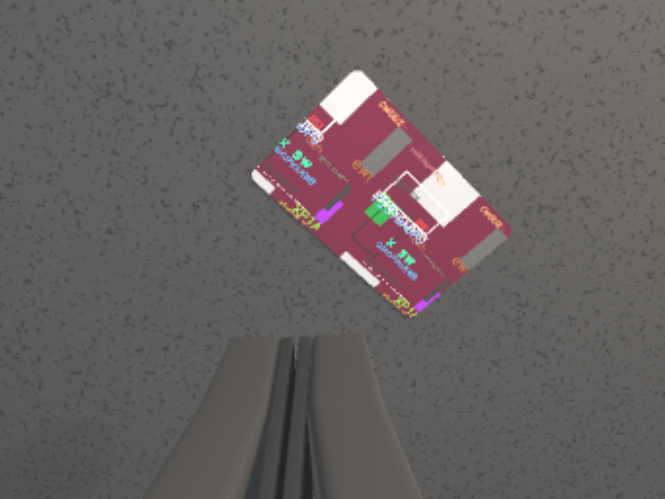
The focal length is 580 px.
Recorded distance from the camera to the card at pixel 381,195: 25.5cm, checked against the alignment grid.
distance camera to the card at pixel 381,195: 25.5cm
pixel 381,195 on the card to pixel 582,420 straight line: 17.2cm
